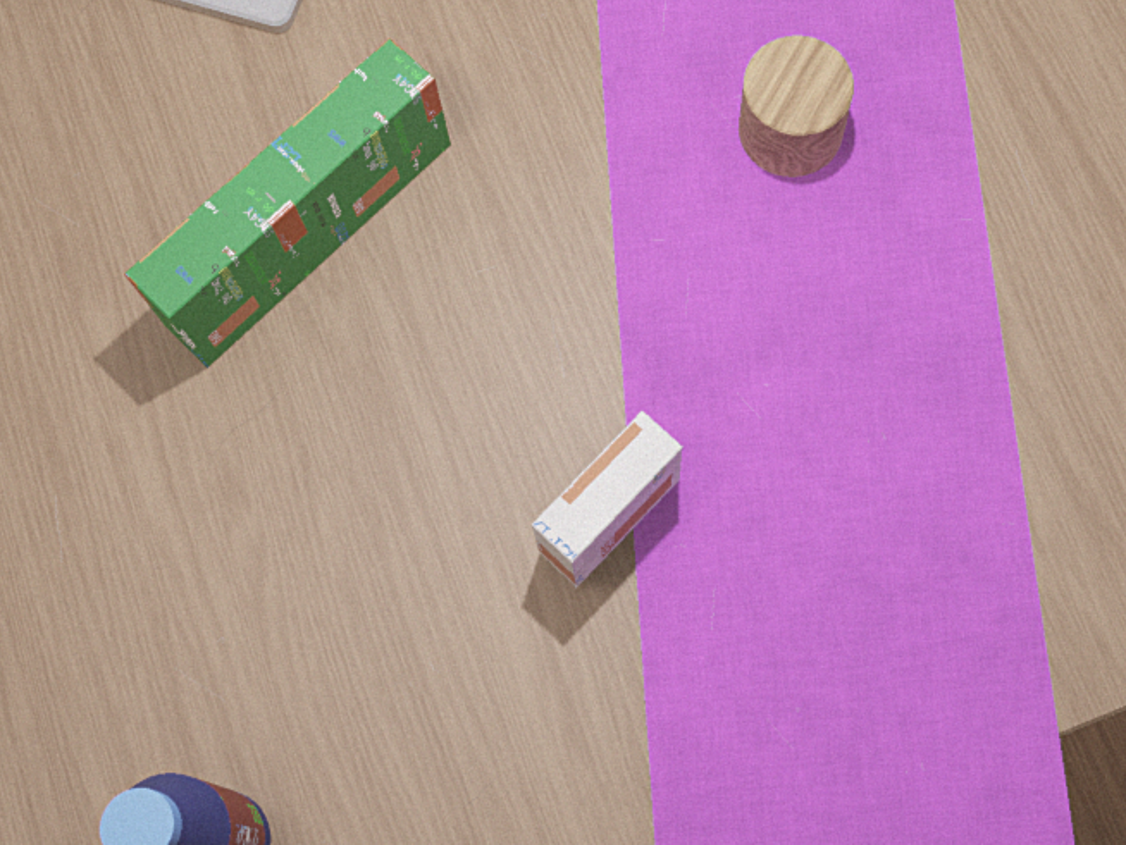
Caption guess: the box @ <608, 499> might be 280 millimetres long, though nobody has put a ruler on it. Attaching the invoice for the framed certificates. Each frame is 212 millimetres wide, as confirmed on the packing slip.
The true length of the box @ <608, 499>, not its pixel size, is 83 millimetres.
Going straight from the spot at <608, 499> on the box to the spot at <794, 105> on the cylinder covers 236 millimetres.
